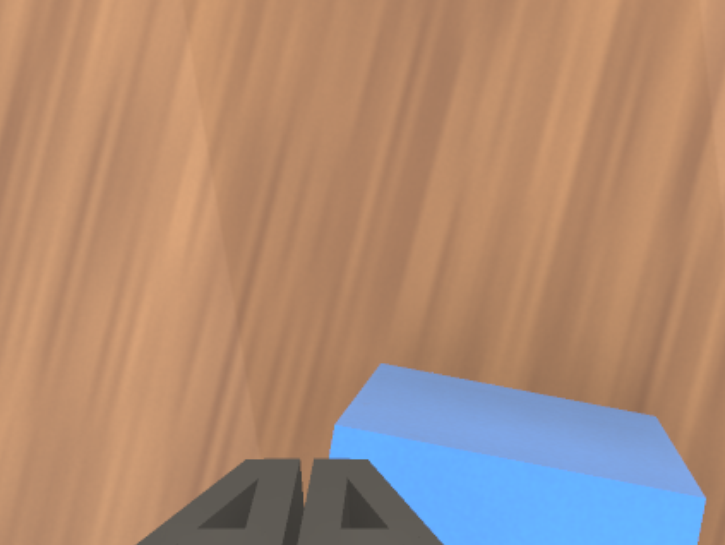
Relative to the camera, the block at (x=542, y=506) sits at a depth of 12.3 cm.
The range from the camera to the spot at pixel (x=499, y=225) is 16.3 cm.
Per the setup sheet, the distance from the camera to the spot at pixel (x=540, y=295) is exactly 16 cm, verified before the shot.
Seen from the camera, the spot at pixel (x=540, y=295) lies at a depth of 16 cm.
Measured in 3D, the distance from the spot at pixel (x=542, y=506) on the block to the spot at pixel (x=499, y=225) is 5.2 cm.
